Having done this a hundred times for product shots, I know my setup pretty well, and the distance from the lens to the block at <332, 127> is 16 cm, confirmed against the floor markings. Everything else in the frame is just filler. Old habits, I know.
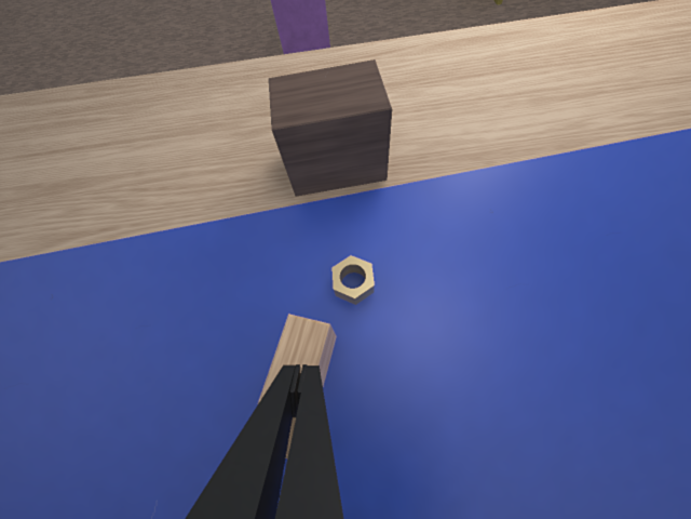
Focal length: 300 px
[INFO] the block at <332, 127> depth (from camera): 16 cm
